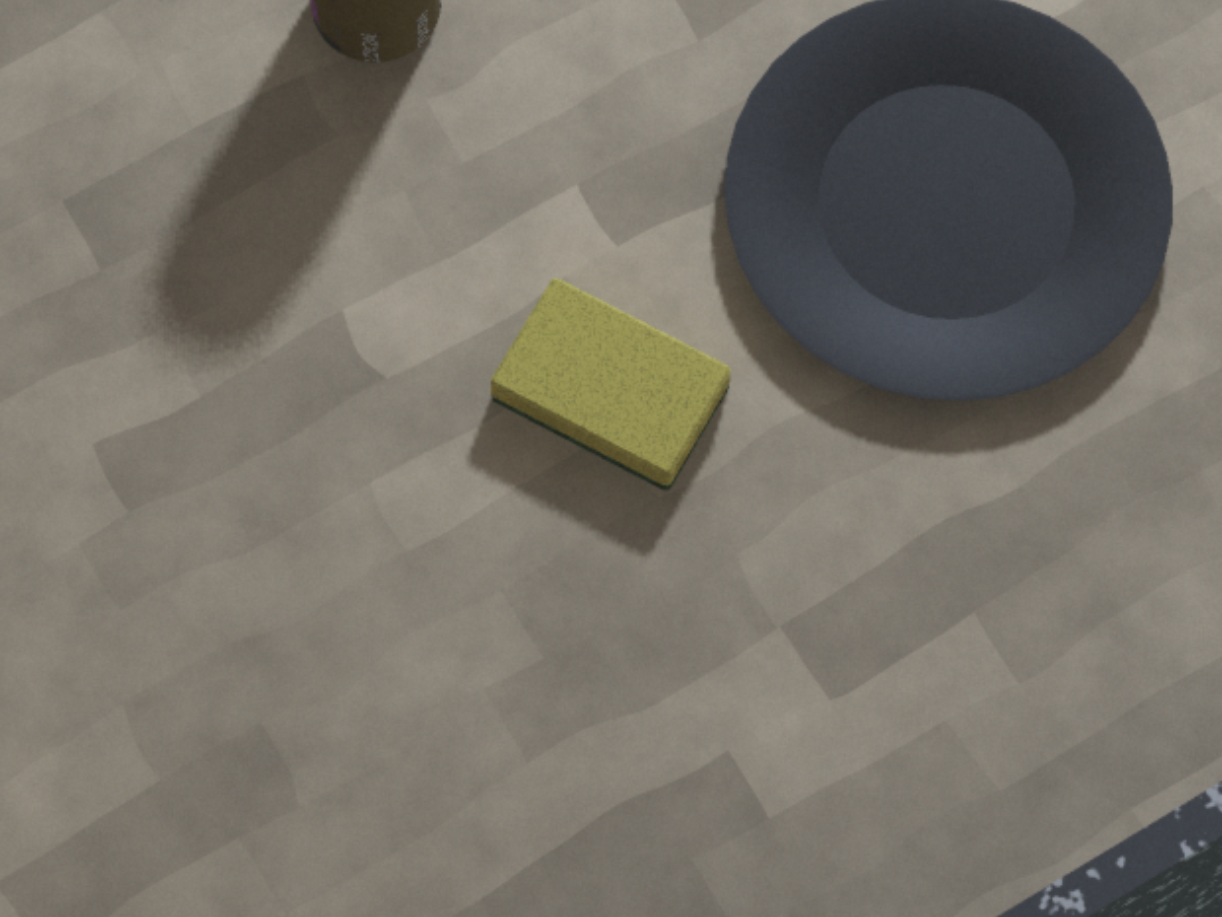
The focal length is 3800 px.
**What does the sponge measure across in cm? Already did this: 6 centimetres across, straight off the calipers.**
6 centimetres

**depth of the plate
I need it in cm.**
166 centimetres

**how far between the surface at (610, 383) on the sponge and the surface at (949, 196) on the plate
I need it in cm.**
18 centimetres

